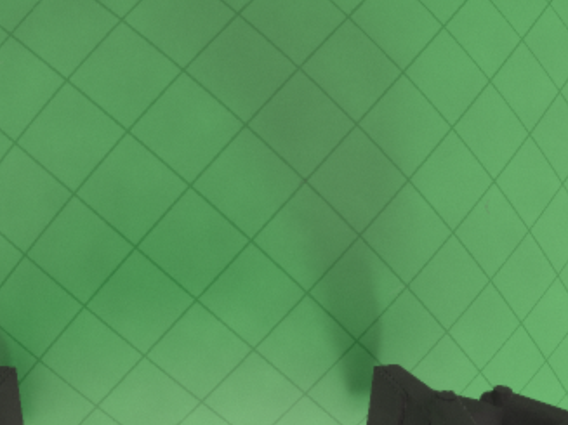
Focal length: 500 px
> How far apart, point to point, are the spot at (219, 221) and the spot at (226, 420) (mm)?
53
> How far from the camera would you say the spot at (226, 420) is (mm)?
123
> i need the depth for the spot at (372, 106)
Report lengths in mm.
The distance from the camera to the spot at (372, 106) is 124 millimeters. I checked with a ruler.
124
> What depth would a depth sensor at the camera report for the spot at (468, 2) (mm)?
128
